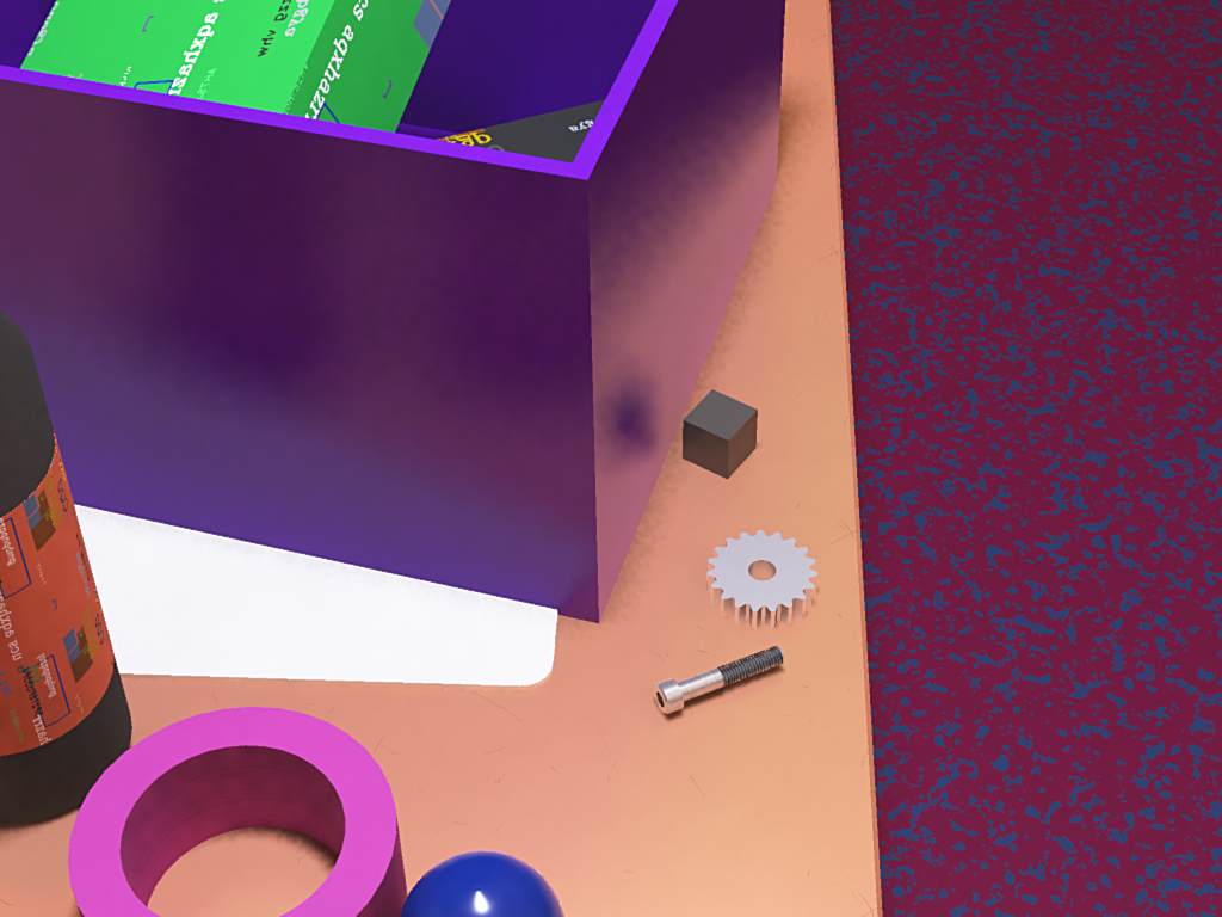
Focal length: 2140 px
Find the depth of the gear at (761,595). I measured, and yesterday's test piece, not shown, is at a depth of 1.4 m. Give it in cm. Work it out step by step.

True span ≈ 4.4 cm
Edges: (707, 579), (816, 579)
Span in pixels = 816 - 707 = 109 px
Depth = focal length · true span / span in pixels = 2140 · 4.4 / 109 = 86.4 cm
